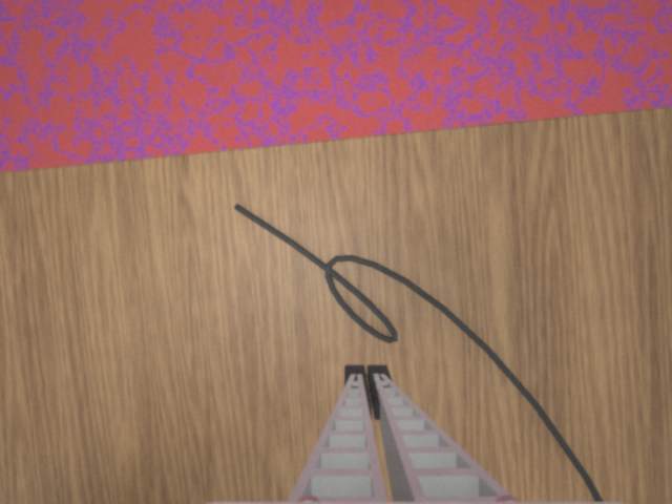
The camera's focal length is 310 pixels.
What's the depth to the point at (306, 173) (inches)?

10.4

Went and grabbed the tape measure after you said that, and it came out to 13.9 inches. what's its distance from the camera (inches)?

13.9

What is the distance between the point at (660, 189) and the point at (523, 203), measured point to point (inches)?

5.5

